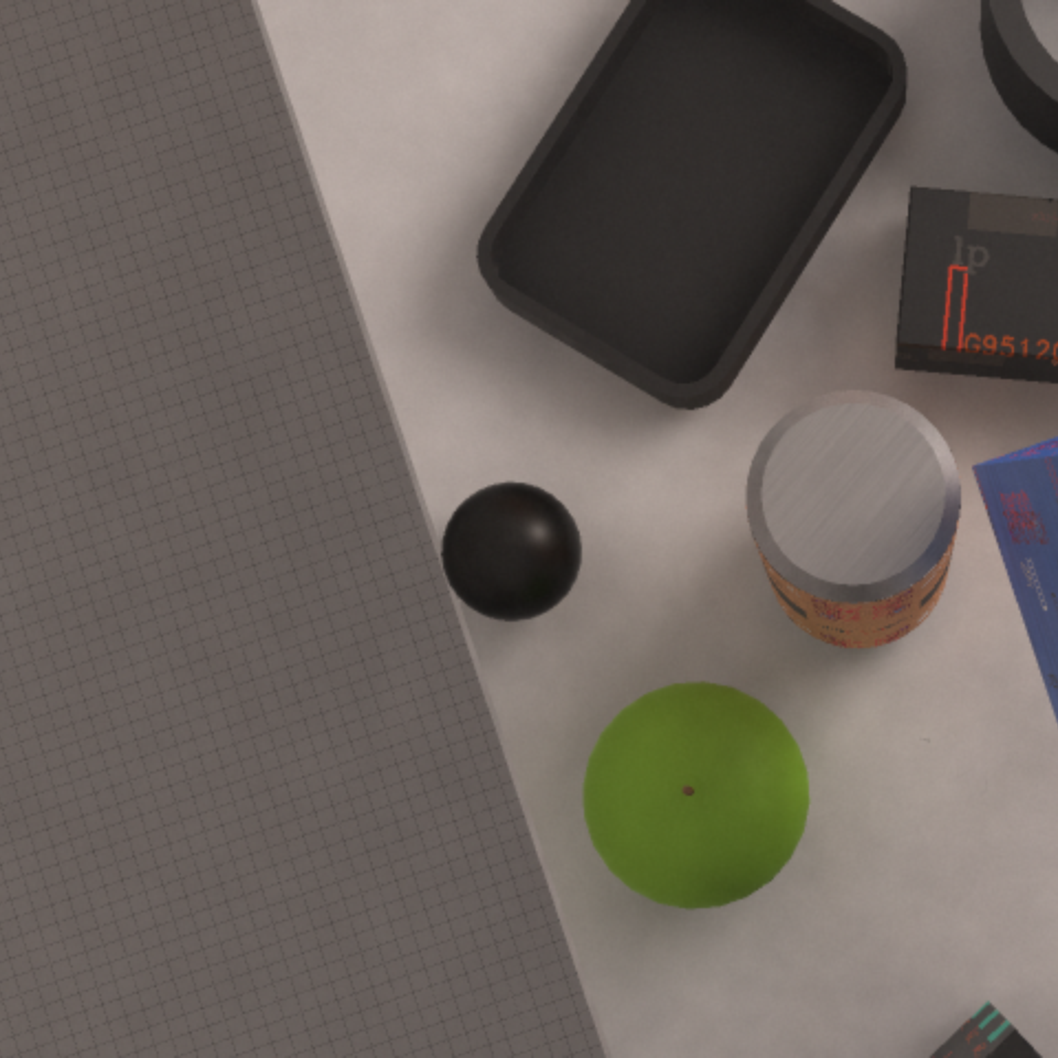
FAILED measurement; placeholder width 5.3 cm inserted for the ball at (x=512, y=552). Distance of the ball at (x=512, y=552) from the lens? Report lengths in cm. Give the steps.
Physical size: about 3.9 cm
Edges: (441, 552), (580, 552)
Apparent size = 580 - 441 = 139 px
Focal length: about 2750 px
Distance from the camera = focal length * physical size / apparent size = 2750 * 3.9 / 139 = 77.2 cm
